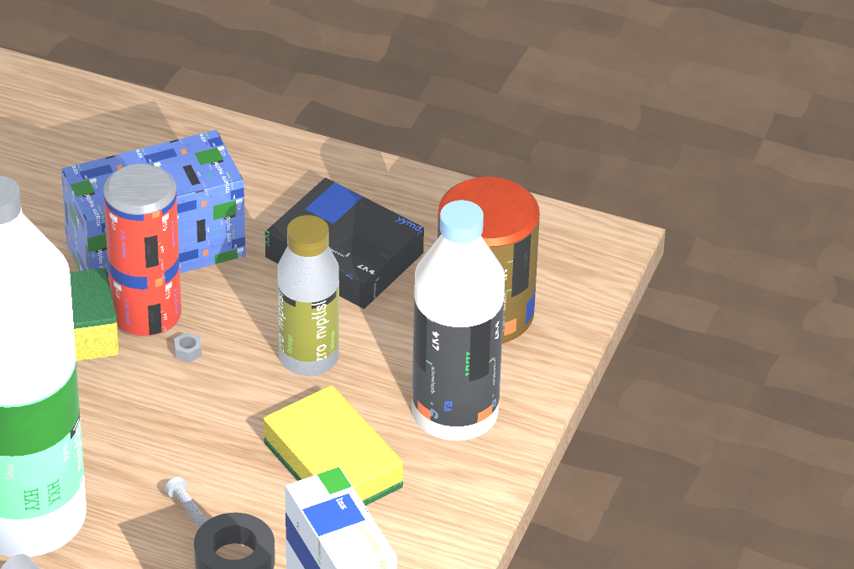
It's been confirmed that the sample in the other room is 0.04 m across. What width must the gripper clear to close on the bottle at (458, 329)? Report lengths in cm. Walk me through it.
Distance ≈ 252.8 cm
Edge pixels: (414, 318), (502, 322)
Apparent size = sqrt((502 - 414)^2 + (322 - 318)^2) = 88 px
Focal length ≈ 3570 px
True size = distance * apparent size / focal length = 252.8 * 88 / 3570 = 6.2 cm
